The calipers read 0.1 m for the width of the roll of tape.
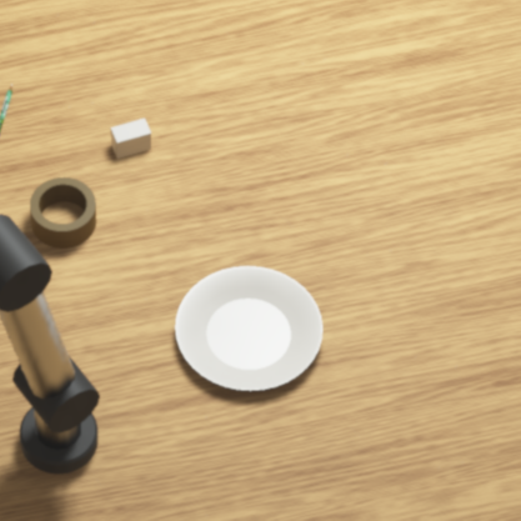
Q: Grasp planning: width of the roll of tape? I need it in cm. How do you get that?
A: Real size ≈ 10.0 cm (as stated)
No estimate is needed, so the answer is 10.0 cm.
